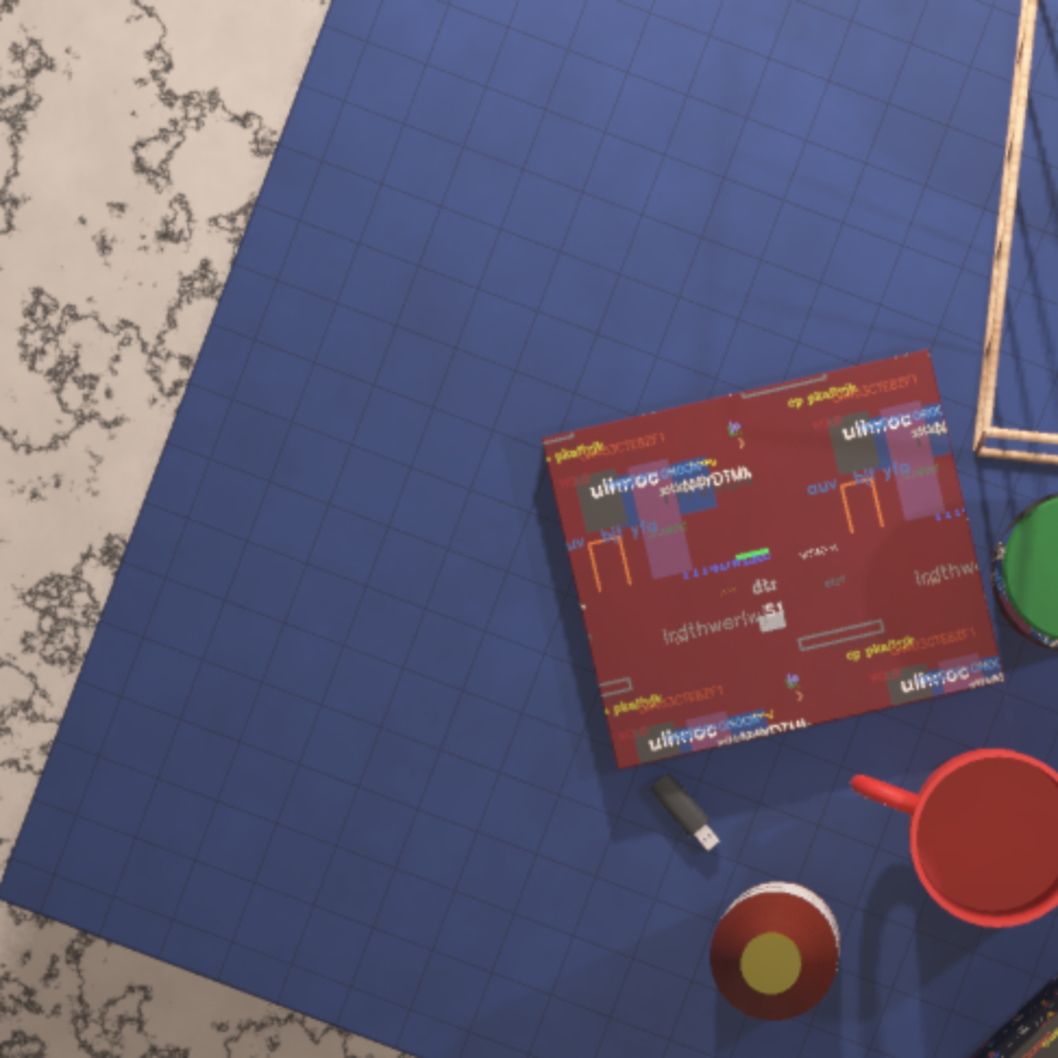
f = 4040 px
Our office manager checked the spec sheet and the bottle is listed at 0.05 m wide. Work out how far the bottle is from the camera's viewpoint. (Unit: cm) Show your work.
Actual size = 5.0 cm (from the question)
Edge pixels: (710, 951), (839, 951)
Size in the image = 839 - 710 = 129 px
Distance from the camera = focal length * actual size / size in the image = 4040 * 5.0 / 129 = 156.6 cm
